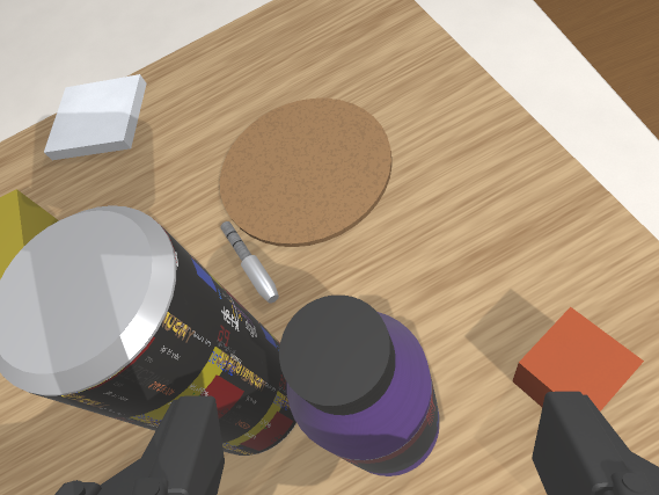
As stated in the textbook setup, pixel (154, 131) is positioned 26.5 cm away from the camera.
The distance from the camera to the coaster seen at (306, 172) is 22.7 cm.
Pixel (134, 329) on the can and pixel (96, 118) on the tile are 21 cm apart.
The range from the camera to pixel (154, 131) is 26.5 cm.
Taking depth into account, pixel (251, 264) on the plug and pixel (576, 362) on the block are 12 cm apart.
